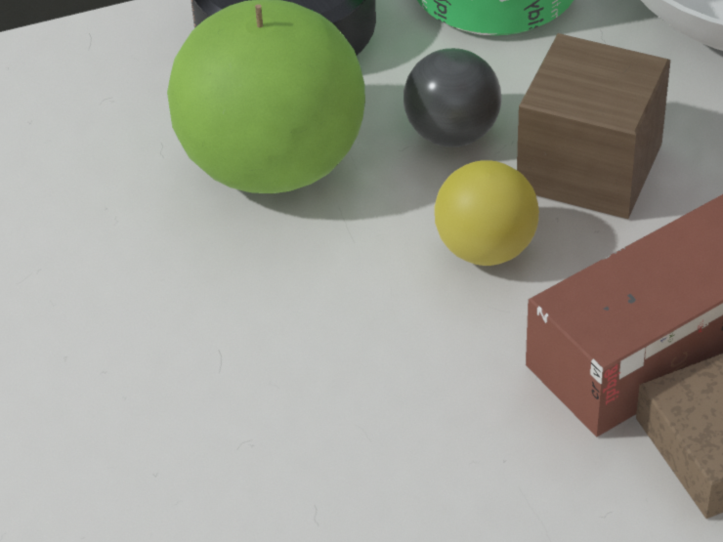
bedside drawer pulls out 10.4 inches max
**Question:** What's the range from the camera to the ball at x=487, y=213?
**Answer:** 29.8 inches

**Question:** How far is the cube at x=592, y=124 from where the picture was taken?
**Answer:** 30.4 inches

